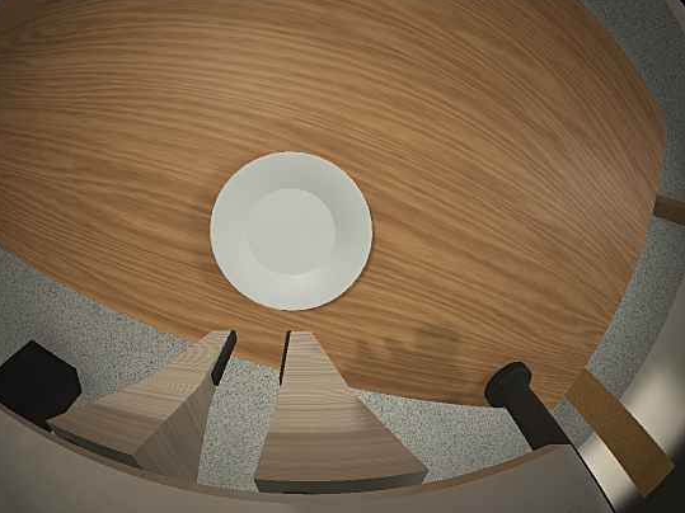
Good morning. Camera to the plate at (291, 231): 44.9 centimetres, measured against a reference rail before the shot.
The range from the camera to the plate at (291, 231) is 44.9 centimetres.
